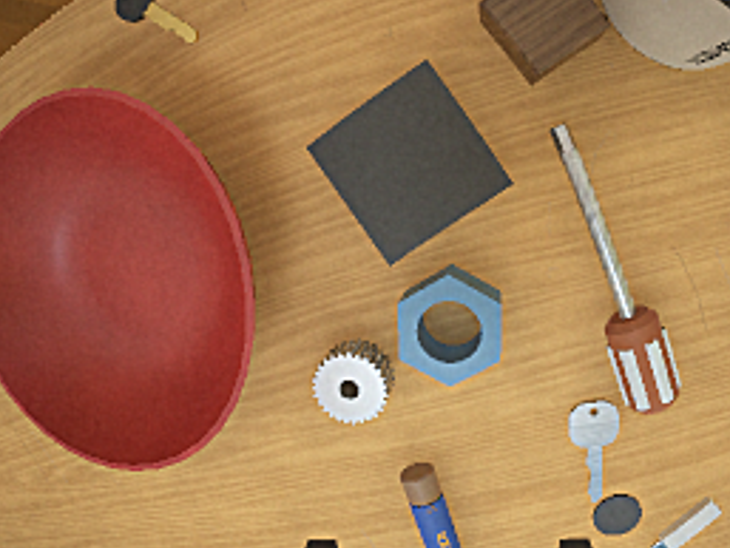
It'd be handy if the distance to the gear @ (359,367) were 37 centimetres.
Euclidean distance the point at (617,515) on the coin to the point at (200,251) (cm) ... 22.6
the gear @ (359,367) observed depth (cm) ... 21.9
